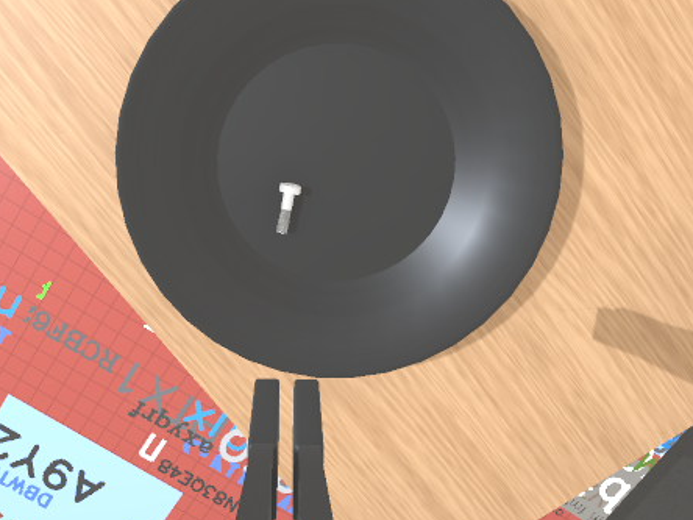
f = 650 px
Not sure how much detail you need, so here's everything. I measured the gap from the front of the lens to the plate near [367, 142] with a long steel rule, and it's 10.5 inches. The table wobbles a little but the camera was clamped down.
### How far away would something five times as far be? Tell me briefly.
Going by the figure you gave, it's 52.5 inches.

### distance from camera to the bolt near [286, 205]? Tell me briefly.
Depth: 10.4 inches.

